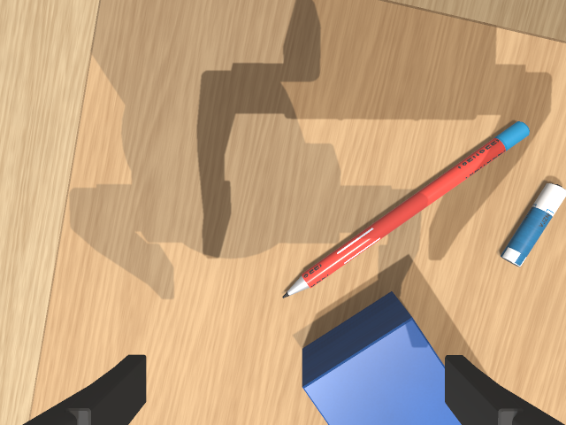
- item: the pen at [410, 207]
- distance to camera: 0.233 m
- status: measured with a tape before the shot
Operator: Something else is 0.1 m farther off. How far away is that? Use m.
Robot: 0.333
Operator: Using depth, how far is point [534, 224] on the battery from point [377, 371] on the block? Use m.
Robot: 0.126
